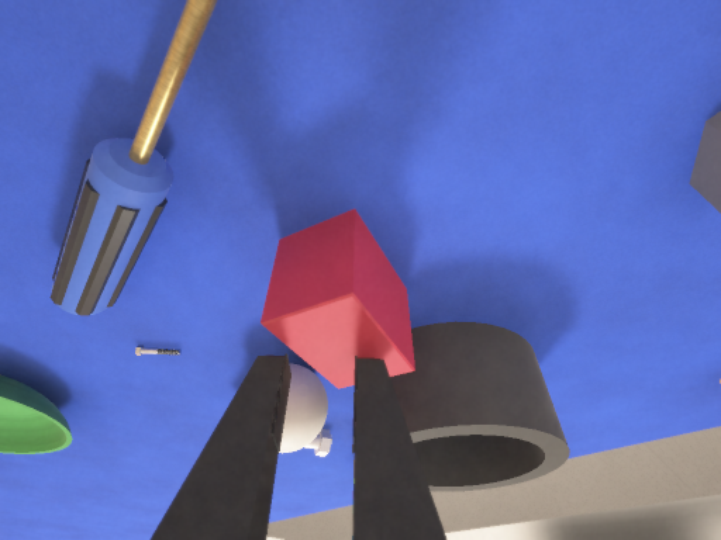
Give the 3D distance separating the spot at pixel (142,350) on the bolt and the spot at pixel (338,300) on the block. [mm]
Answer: 139
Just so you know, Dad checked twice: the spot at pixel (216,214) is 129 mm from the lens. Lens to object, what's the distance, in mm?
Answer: 129
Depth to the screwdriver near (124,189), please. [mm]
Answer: 98
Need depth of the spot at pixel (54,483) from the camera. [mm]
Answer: 369
